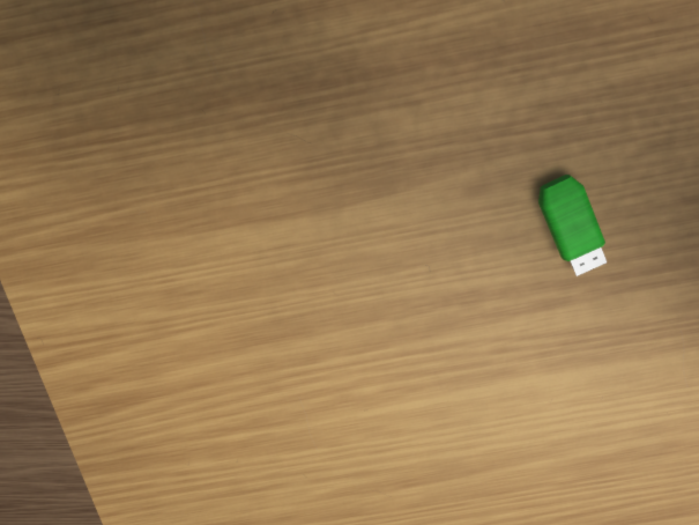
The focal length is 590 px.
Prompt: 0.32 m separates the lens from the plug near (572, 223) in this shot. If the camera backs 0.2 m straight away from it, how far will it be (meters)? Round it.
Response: 0.52 m

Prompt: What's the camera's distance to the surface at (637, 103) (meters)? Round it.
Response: 0.31 m

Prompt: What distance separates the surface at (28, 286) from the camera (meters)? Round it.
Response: 0.36 m

